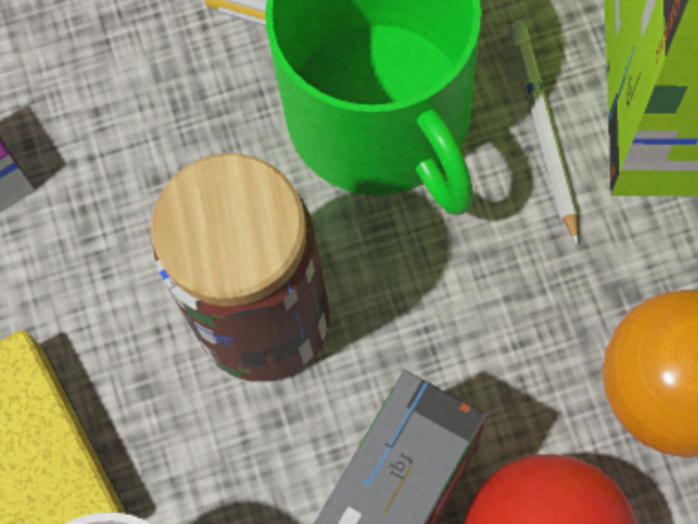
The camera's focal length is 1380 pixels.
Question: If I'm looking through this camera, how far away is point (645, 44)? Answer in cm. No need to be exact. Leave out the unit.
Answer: 57

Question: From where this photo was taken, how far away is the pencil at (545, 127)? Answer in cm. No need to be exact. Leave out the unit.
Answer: 67

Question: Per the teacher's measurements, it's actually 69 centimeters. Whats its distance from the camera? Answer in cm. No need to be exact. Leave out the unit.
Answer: 69

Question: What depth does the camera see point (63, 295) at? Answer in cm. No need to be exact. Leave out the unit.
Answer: 68

